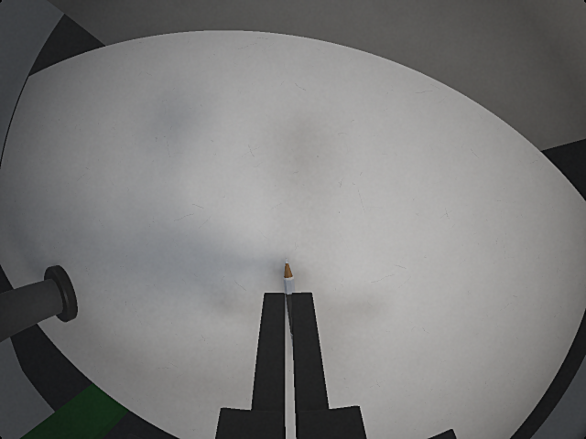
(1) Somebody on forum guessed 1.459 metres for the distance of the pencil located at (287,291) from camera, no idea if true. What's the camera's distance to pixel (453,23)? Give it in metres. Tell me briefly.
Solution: Pixel (453,23) sits 0.228 metres from the camera.
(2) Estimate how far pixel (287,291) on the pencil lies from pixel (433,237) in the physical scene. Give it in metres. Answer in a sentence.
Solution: The segment joining pixel (287,291) on the pencil and pixel (433,237) has a length of 0.141 metres.
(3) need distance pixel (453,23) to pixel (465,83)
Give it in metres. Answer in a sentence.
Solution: Measured in 3D, the distance from pixel (453,23) to pixel (465,83) is 0.19 metres.
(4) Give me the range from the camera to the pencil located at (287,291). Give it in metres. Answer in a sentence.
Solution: In camera coordinates, the pencil located at (287,291) has a depth of 0.182 metres.
